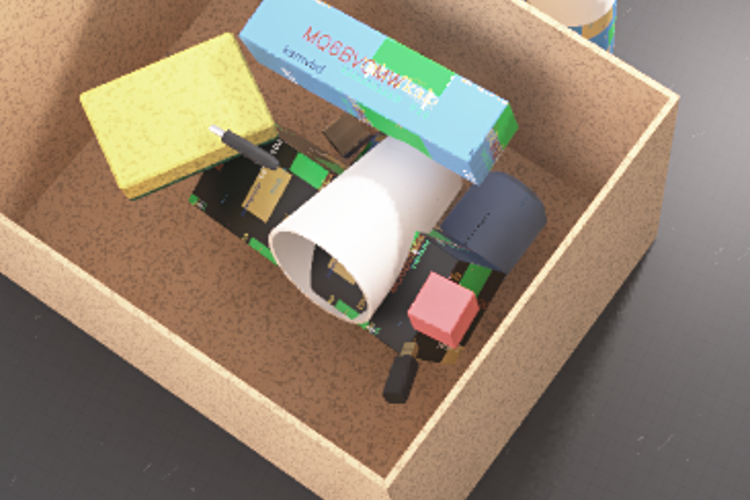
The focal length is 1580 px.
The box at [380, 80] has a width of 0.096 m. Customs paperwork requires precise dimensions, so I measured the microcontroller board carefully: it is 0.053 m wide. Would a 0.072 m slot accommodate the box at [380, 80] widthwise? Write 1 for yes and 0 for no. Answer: 0
